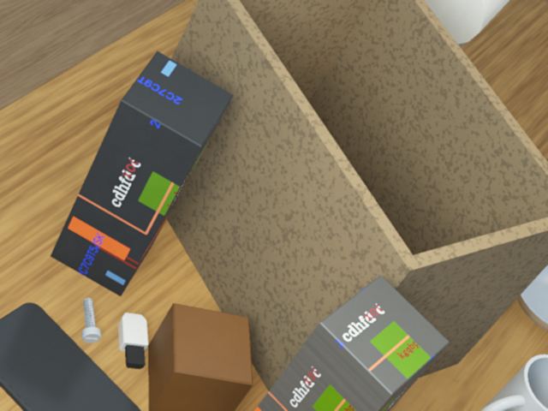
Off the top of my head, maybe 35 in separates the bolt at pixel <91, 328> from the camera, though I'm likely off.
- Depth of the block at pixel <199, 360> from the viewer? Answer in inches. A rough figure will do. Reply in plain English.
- The camera is separated from the block at pixel <199, 360> by 40 in.
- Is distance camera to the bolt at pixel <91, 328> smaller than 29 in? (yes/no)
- No
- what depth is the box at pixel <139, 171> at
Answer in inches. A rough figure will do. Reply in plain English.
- The box at pixel <139, 171> sits 39 in from the camera.
